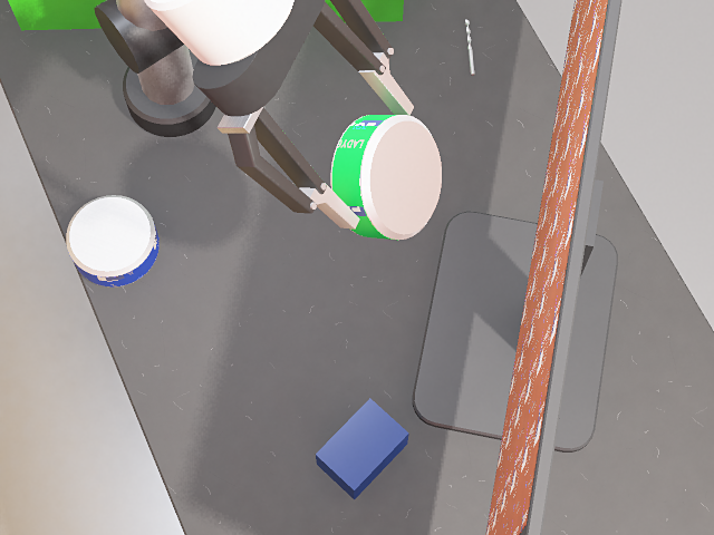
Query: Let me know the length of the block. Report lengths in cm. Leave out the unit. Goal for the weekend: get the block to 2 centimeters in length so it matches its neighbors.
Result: 8
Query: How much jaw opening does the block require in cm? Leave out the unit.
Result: 5
